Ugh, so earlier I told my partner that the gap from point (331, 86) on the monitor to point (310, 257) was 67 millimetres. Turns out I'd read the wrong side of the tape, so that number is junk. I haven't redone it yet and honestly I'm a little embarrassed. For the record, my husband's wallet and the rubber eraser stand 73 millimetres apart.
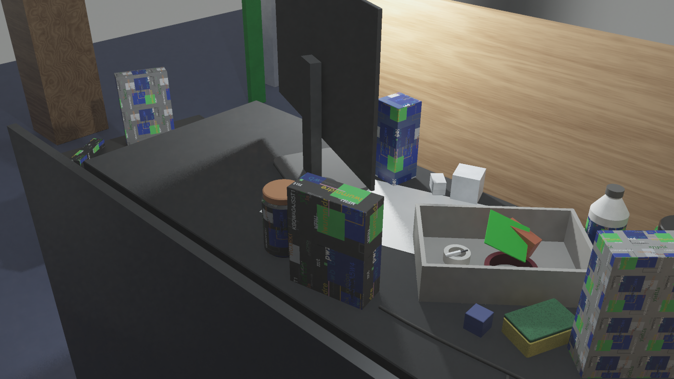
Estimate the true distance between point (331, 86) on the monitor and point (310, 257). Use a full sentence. A string stretched from point (331, 86) on the monitor to point (310, 257) would measure 385 millimetres.
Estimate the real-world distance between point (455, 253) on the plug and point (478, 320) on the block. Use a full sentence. The vector from point (455, 253) on the plug to point (478, 320) on the block has a length of 180 millimetres.
